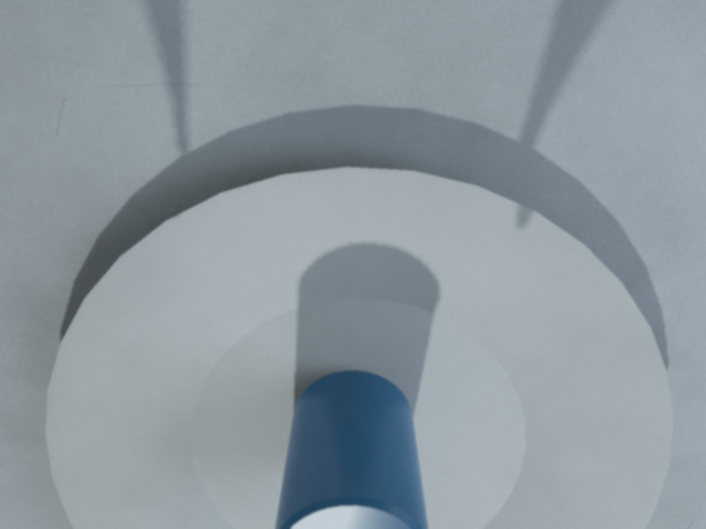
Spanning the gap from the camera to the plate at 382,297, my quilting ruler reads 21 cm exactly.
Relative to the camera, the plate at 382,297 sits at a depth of 21 cm.
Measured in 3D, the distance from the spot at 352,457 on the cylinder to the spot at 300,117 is 10.5 cm.
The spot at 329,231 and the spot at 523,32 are 8.4 cm apart.
